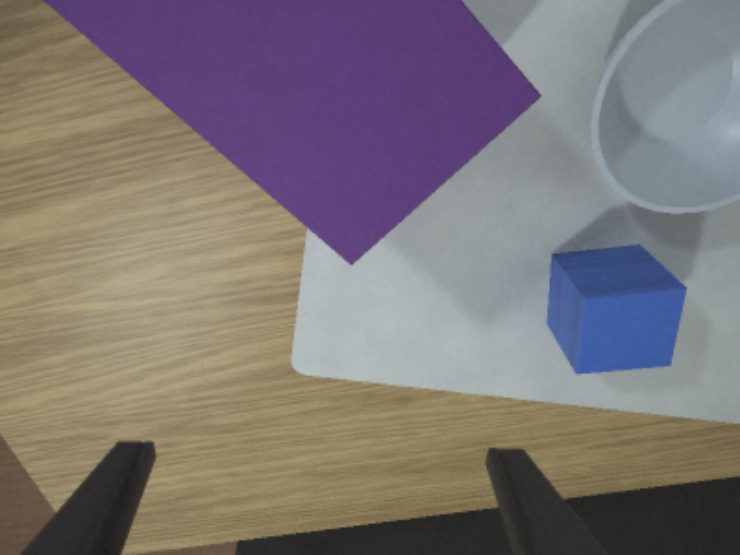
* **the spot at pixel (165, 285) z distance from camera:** 0.309m
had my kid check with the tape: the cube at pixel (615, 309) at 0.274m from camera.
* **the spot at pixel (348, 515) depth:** 0.419m
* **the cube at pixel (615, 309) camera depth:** 0.274m
